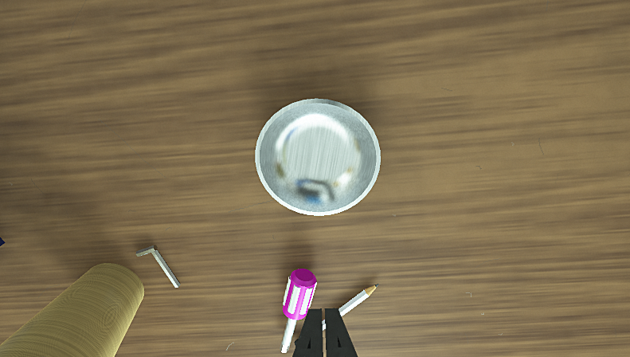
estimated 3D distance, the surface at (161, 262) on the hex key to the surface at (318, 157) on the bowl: 16.9 cm.
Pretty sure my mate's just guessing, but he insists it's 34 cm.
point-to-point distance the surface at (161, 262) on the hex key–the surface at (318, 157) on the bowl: 16.9 cm.
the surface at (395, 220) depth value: 30.7 cm.
